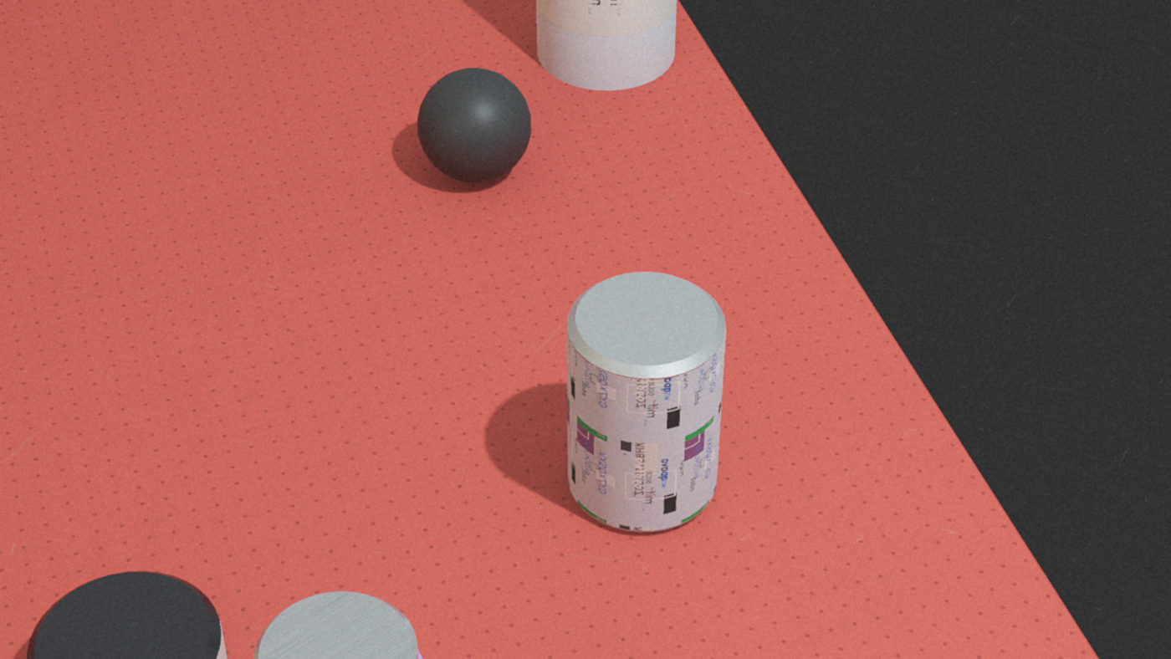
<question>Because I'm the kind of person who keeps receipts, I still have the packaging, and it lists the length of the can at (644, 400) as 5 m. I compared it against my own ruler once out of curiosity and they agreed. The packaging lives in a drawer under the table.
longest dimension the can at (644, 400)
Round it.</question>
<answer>That 5 m doesn't fit this picture. I'd estimate 5 inches.</answer>
